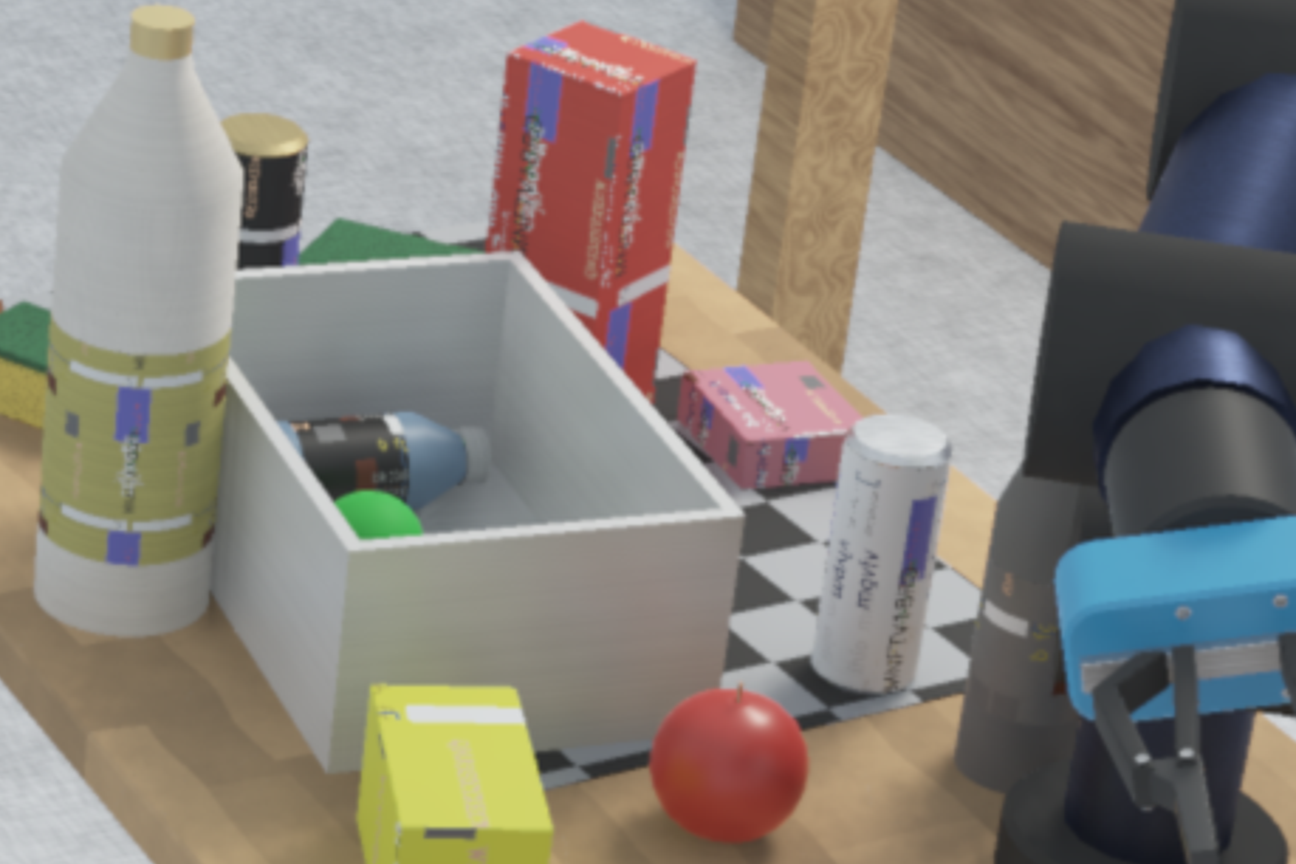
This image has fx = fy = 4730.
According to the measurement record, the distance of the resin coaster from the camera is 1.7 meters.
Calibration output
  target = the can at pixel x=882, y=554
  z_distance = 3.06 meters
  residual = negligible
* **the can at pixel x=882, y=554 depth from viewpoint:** 3.06 meters
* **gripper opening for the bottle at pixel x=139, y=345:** 0.11 meters
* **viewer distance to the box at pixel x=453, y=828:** 2.74 meters
